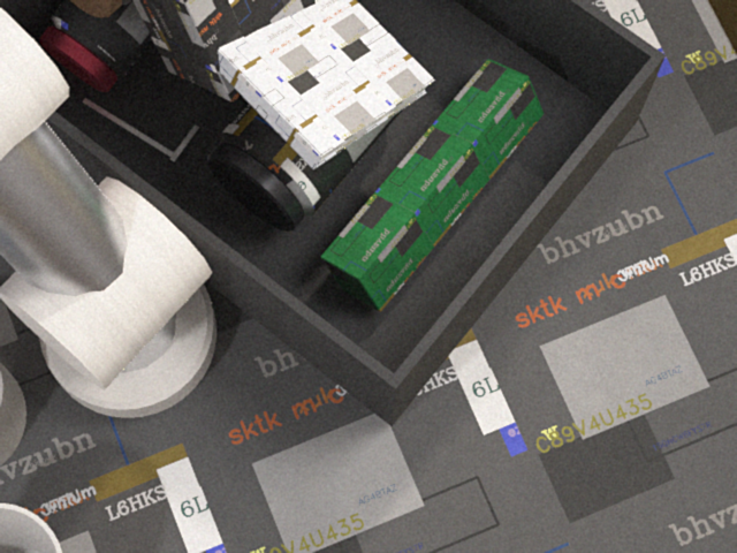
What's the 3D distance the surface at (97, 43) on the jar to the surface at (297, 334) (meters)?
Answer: 0.261
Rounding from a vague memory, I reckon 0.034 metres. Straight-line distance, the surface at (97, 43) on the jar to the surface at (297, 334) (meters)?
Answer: 0.261
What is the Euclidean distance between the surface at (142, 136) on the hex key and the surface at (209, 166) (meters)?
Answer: 0.073
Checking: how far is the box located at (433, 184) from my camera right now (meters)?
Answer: 1.142
